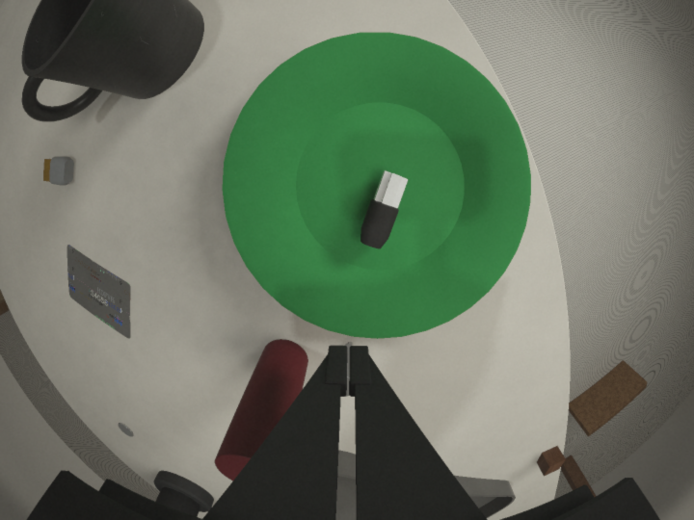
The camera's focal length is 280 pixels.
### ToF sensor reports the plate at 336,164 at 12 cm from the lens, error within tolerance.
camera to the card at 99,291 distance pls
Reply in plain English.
That's 14.6 cm.

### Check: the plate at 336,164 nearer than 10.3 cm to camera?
No

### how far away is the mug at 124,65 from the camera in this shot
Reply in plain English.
The camera is 7.1 cm from the mug at 124,65.

